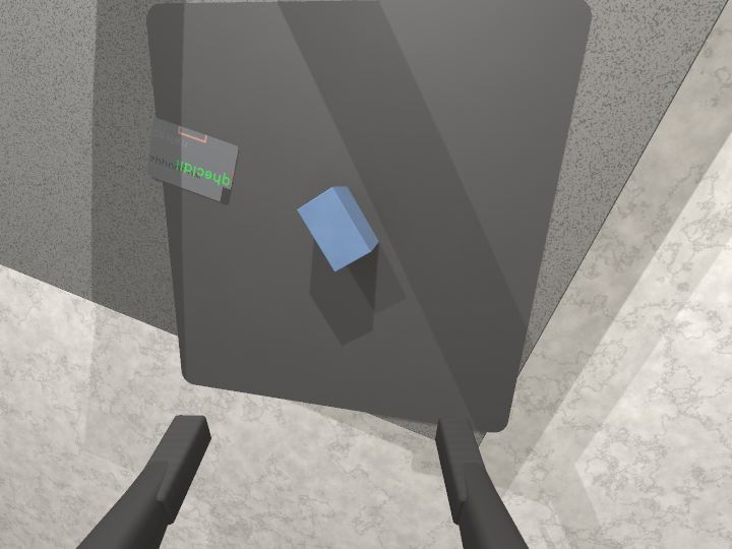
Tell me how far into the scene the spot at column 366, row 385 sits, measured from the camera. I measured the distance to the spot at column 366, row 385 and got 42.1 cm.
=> 42.1 cm
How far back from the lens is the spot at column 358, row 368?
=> 41.7 cm
